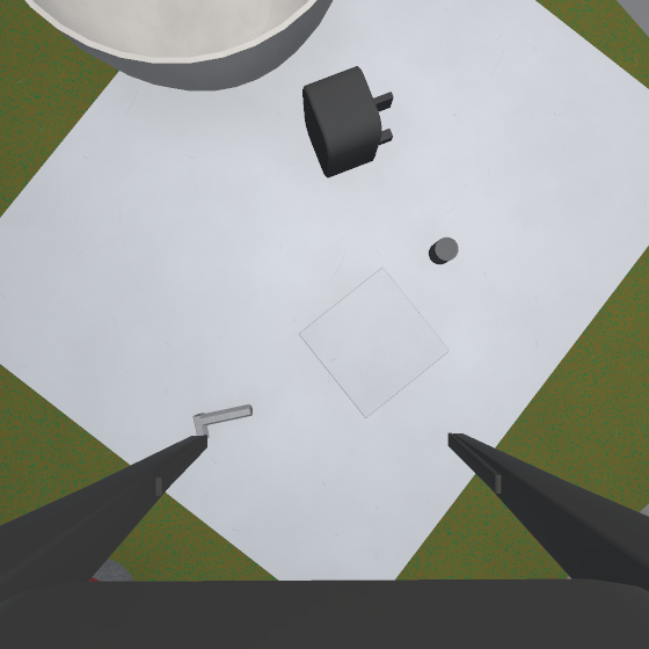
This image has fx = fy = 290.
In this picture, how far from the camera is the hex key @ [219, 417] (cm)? 19.6 centimeters.
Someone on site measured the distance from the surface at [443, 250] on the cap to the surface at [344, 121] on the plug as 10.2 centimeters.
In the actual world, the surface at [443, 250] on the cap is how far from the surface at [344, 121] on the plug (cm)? 10.2 centimeters.
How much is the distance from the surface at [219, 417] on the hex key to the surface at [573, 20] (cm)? 39 centimeters.
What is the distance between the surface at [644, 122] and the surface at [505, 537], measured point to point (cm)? 32.2 centimeters.
